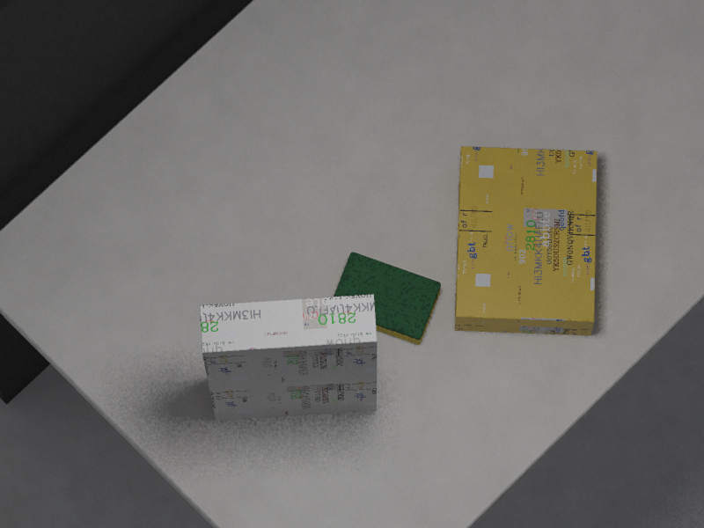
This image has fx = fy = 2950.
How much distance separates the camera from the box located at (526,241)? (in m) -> 3.48
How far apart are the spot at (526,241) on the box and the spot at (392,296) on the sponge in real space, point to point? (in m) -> 0.17
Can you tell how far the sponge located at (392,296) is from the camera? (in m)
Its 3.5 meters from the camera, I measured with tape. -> 3.5
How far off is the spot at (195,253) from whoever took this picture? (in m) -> 3.55
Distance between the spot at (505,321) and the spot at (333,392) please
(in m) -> 0.23
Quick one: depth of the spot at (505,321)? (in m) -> 3.47
